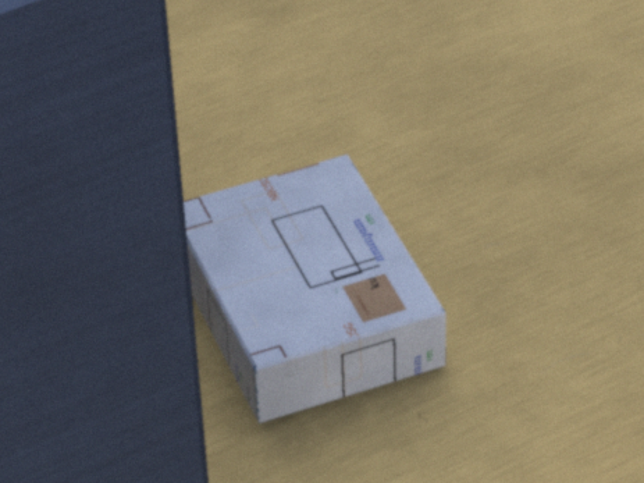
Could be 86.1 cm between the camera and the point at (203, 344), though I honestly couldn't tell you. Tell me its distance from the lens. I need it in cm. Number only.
75.5
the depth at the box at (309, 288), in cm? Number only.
73.9
